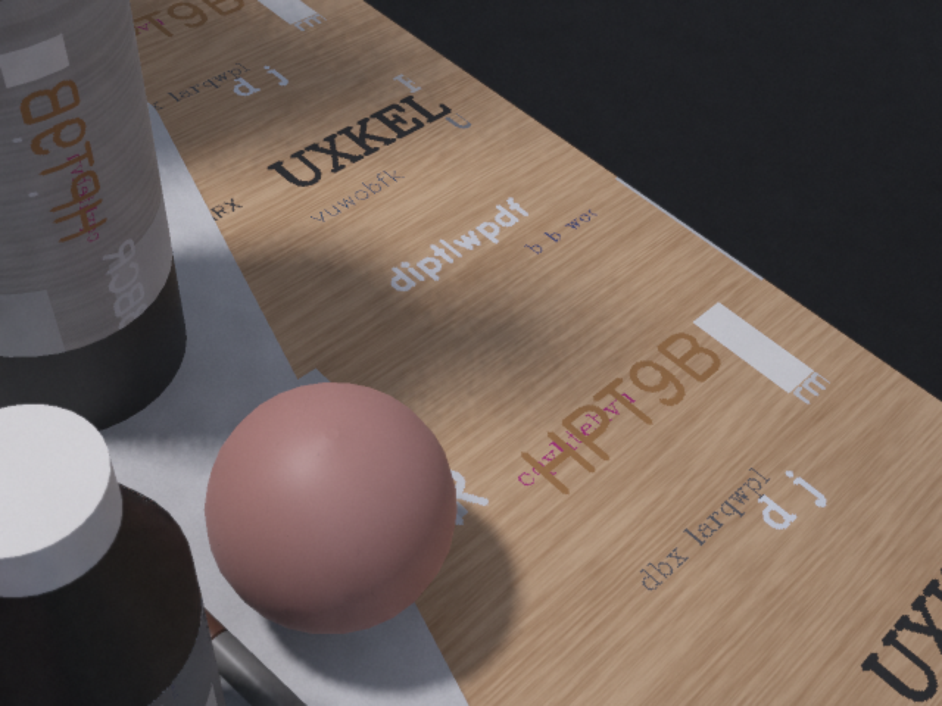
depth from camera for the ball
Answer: 25.3 cm, roughly.
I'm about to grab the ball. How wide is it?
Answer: I'd estimate 6.3 cm.
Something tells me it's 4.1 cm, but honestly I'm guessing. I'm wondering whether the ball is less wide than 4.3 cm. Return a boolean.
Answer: False
